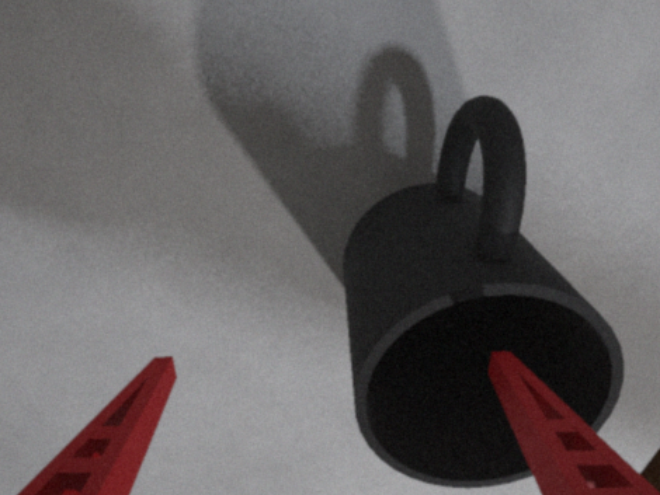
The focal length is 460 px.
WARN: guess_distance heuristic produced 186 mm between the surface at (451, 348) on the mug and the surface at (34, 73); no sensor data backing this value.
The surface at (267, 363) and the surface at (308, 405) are 32 mm apart.
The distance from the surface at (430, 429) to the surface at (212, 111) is 132 mm.
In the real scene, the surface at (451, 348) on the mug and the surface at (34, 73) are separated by 184 mm, point to point.
